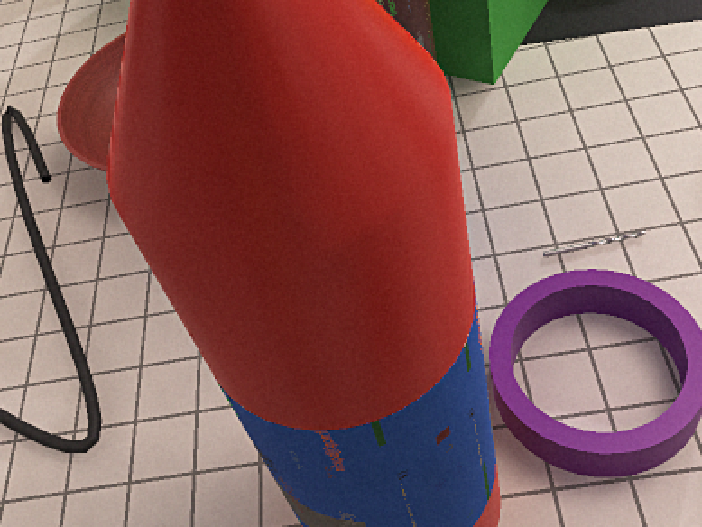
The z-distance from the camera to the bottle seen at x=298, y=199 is 18 cm.
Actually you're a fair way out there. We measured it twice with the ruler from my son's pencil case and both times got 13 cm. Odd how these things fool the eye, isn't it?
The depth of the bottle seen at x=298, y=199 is 13 cm.
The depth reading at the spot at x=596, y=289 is 30 cm.
